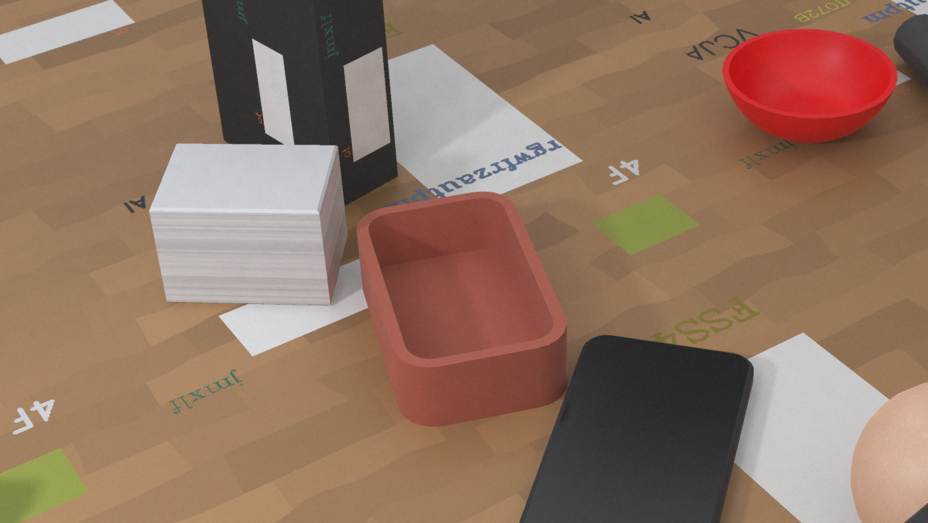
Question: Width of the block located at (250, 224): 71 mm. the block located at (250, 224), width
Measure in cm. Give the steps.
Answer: Actual span ~ 7.1 cm (given)
There's nothing to calculate: the width is 7.1 cm.
